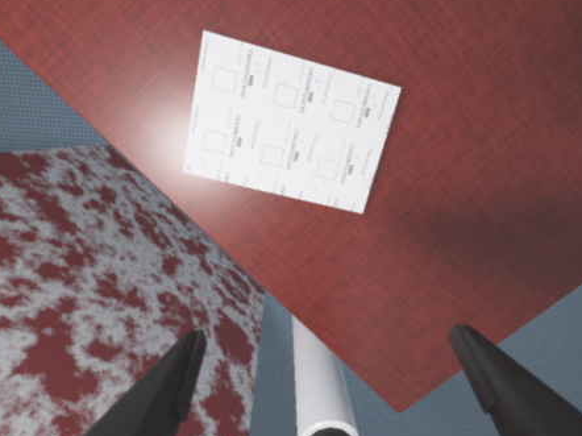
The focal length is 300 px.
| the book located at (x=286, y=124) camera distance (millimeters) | 313 |
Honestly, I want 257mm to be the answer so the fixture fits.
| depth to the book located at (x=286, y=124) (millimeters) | 313 |
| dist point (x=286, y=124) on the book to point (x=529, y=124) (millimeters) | 284 |
